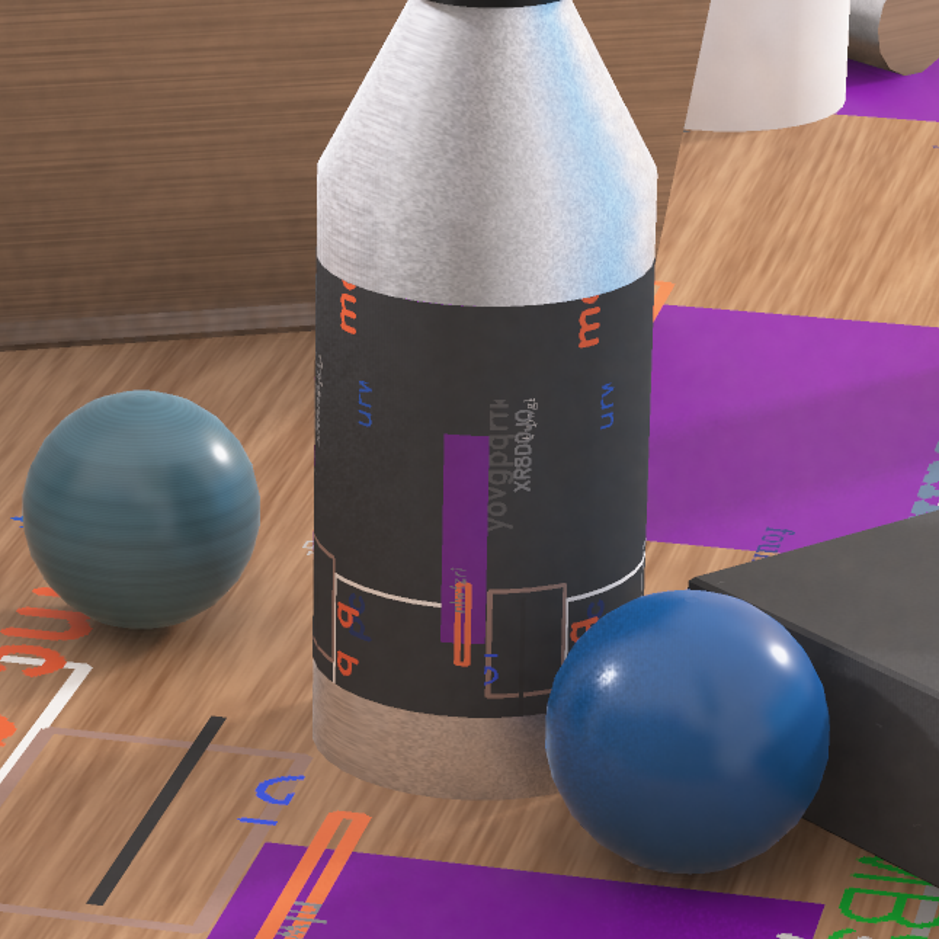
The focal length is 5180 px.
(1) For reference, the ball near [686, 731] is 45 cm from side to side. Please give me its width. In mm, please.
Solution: About 45 mm, going by the photo. Is 45 cm a typo?
